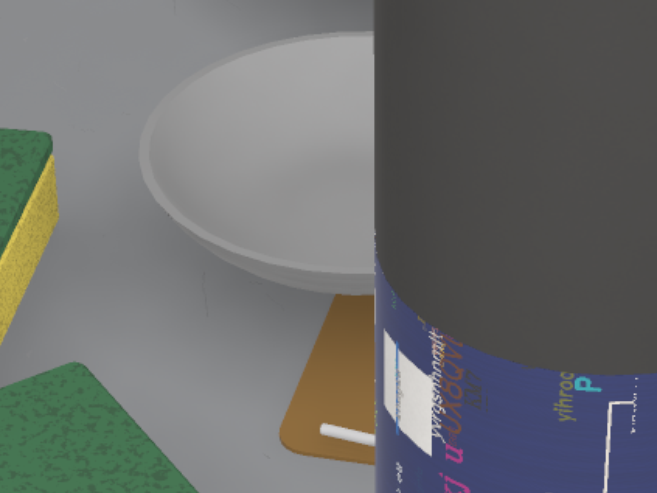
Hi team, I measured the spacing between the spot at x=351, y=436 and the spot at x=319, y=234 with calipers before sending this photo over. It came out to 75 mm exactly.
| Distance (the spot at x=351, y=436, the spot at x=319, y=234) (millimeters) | 75 |
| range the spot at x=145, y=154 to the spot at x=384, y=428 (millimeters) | 209 |
